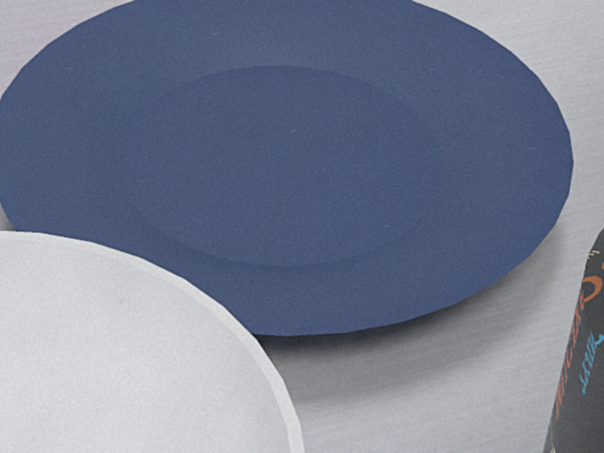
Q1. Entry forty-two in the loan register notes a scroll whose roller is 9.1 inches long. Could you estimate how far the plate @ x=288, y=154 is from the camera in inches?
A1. 16.8

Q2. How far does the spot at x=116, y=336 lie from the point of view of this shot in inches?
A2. 13.3

